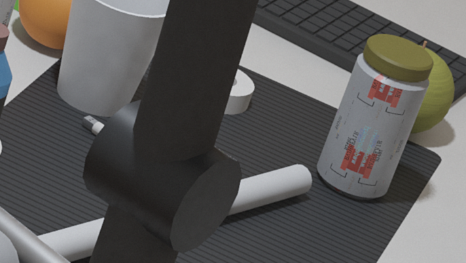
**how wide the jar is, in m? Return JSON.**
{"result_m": 0.06}

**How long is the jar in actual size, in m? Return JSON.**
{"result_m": 0.14}

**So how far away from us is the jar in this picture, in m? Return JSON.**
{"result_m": 1.97}

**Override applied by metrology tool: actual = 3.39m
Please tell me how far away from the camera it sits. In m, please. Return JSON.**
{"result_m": 3.39}

